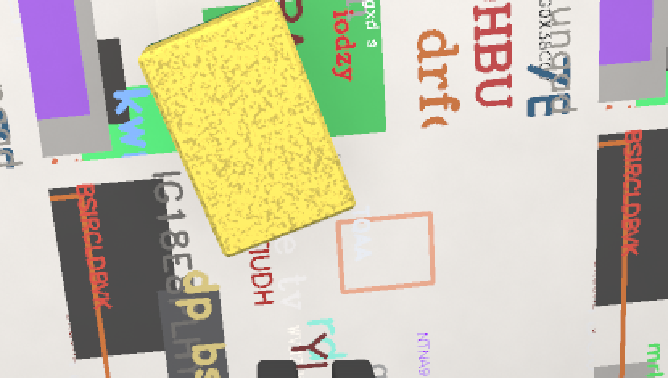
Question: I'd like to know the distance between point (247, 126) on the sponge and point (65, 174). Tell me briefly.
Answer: Looks like 91 millimetres.

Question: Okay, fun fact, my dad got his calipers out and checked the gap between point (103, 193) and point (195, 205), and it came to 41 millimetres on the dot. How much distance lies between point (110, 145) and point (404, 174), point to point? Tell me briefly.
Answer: Straight line: 132 millimetres.

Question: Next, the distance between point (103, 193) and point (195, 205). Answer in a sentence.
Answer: It's 41 millimetres.

